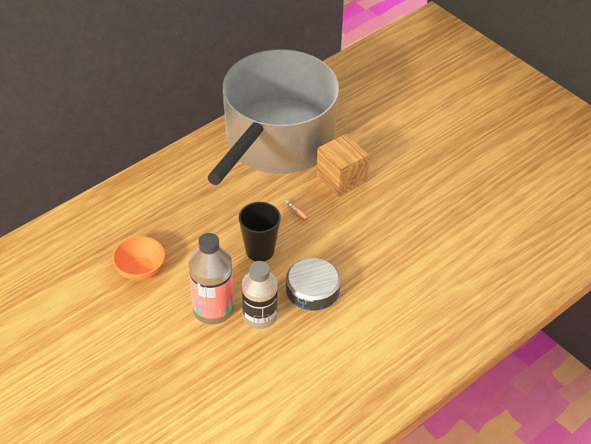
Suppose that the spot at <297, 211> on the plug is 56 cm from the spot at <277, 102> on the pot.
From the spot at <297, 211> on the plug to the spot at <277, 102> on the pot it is 56 cm.
